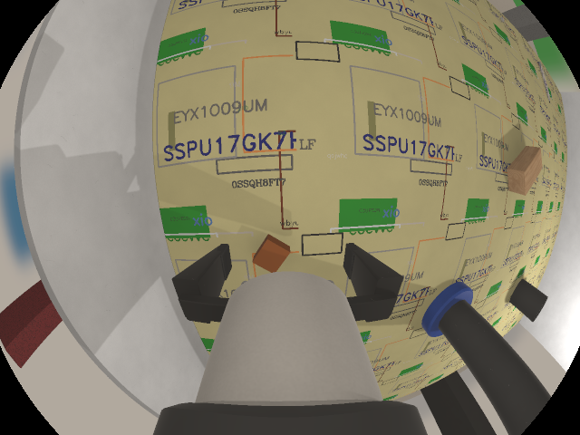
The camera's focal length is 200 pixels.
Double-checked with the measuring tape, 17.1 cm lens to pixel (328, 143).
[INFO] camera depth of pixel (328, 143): 17.1 cm.
